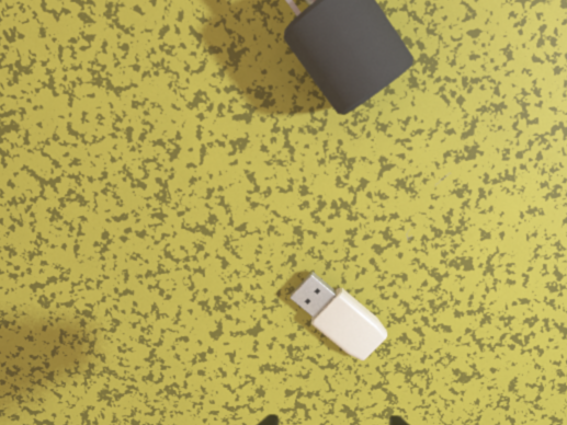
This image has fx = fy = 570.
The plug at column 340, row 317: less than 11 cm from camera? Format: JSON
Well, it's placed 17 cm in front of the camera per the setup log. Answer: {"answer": false}
